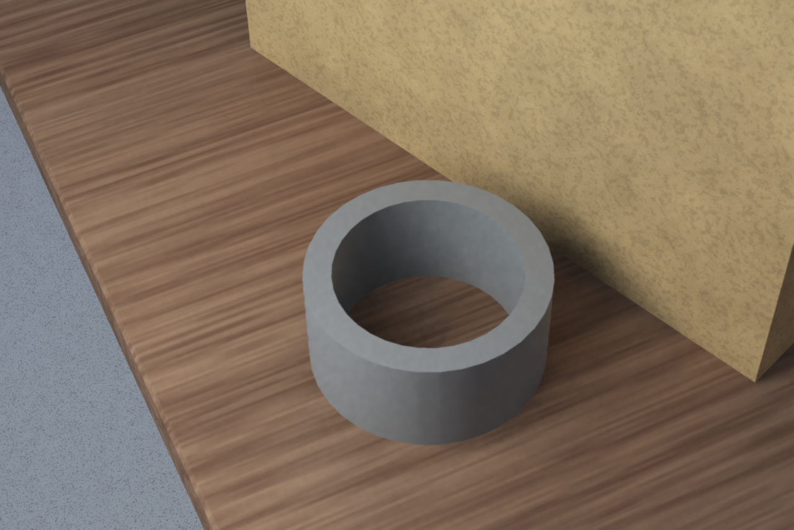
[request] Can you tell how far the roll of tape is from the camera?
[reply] 65 centimetres
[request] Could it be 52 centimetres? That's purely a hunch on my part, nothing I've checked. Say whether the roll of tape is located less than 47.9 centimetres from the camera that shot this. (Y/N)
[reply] N
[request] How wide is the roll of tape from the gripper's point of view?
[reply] 9.4 centimetres
